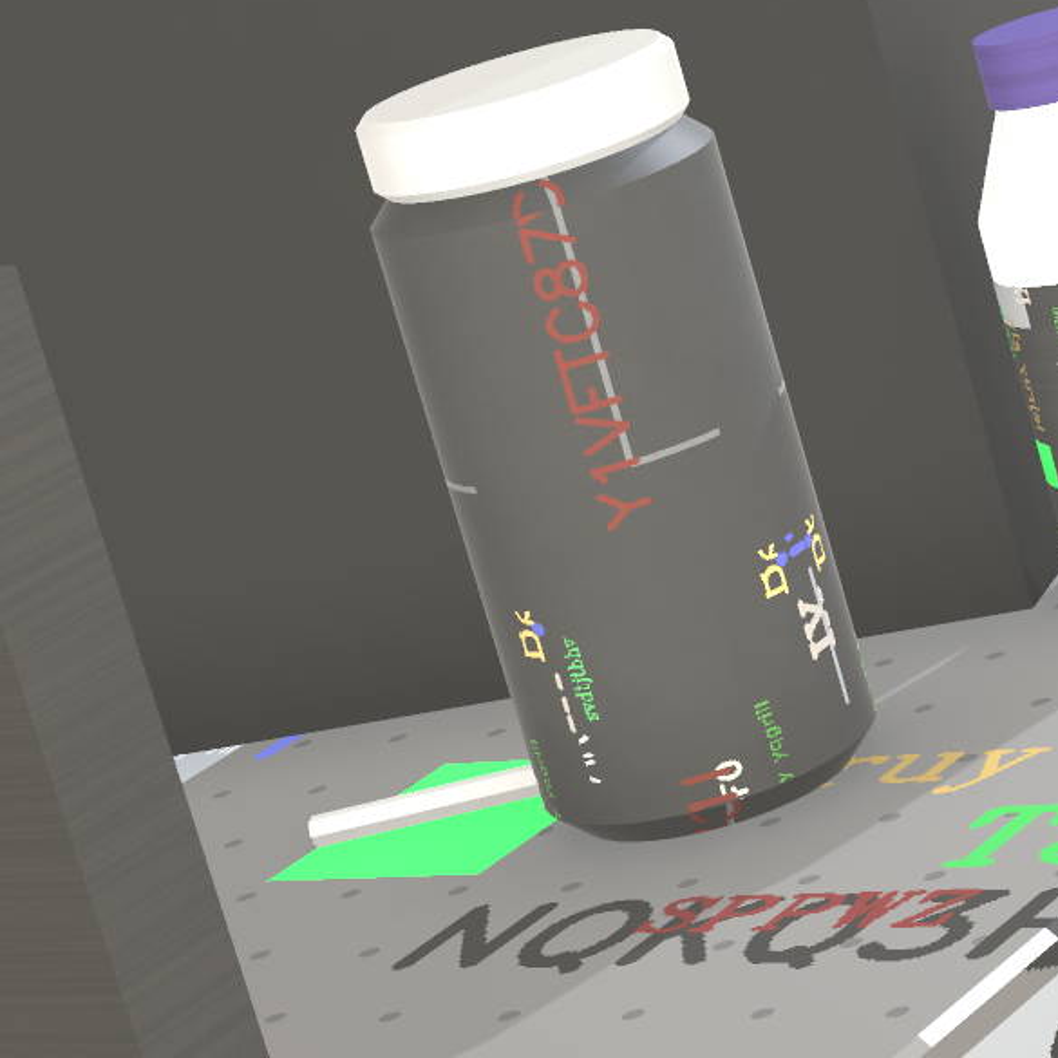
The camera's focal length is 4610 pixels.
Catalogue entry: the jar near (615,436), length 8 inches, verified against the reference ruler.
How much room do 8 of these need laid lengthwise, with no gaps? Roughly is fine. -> 64 inches
